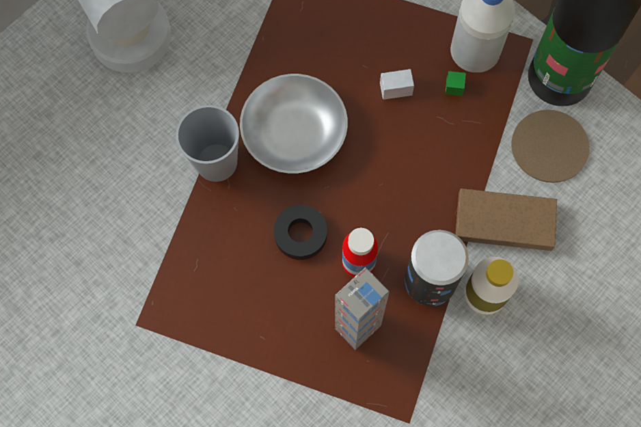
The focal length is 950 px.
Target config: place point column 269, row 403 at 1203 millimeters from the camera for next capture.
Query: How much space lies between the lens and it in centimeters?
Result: 116.9 cm, roughly.
